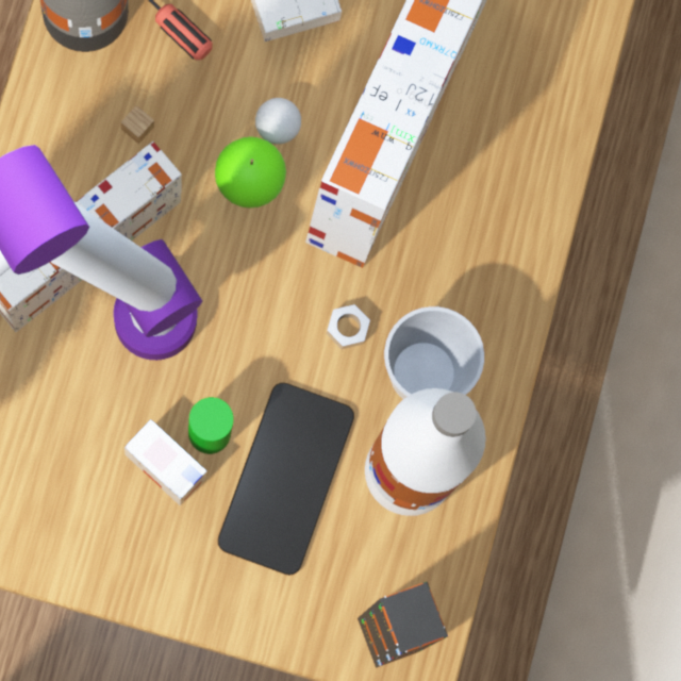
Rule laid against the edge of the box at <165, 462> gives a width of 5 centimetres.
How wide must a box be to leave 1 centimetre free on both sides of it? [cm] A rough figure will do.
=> 7 centimetres
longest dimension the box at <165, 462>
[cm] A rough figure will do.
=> about 9 centimetres
